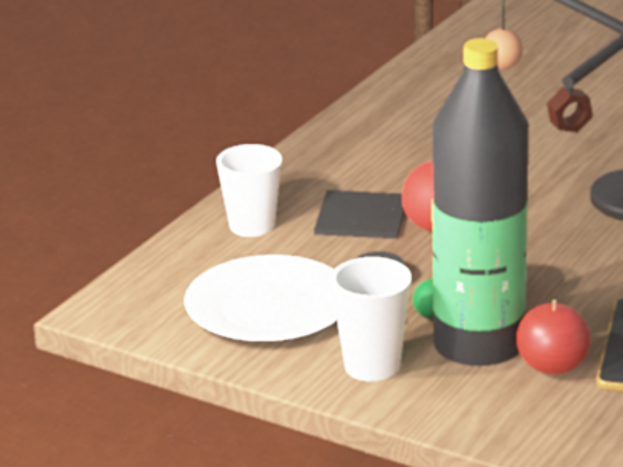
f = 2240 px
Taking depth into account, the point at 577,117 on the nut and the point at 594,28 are 0.6 metres apart.
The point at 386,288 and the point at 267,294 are 0.17 metres apart.
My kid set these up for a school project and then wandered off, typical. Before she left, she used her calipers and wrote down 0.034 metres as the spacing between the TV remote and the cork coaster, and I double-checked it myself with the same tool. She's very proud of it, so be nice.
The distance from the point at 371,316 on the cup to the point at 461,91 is 0.22 metres.
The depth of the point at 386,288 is 2.11 metres.
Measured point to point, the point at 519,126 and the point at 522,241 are 0.12 metres apart.
